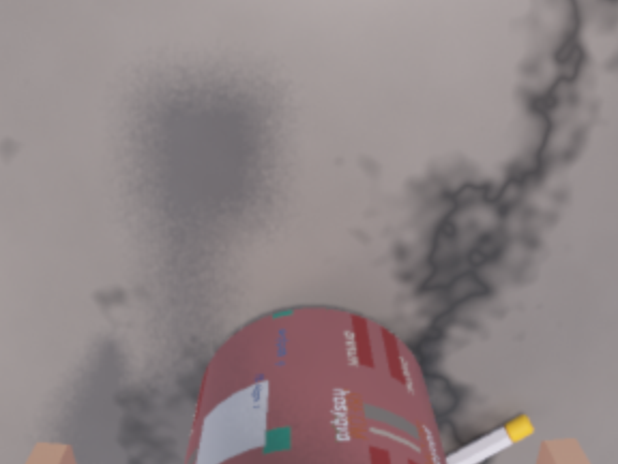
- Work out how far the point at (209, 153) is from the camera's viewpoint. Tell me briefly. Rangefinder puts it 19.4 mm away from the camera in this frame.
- That 19.4 mm doesn't fit this picture. I'd estimate 19.4 centimetres.
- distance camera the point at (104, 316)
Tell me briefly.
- About 21.4 centimetres from the camera.
